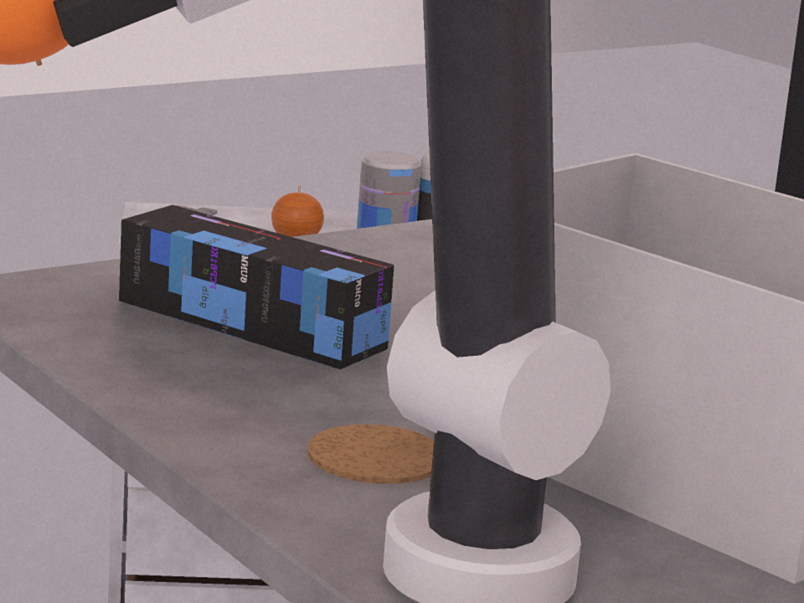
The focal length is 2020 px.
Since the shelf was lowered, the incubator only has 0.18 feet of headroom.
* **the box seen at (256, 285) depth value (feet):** 5
